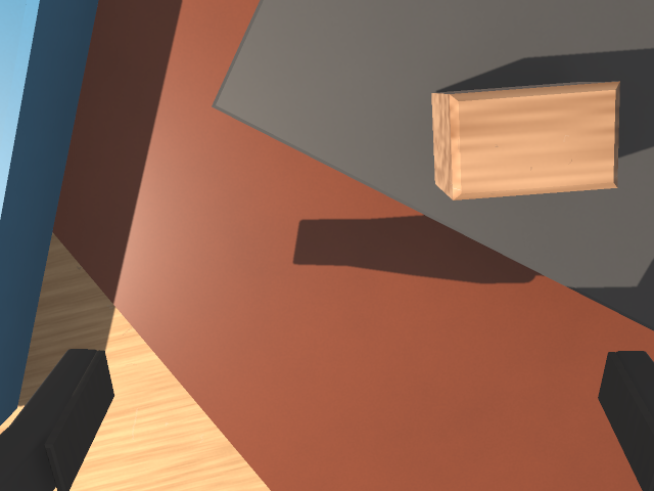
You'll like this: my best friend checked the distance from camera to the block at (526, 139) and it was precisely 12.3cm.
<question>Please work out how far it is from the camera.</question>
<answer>12.3cm</answer>
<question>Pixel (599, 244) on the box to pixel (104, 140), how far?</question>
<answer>around 13.4cm</answer>
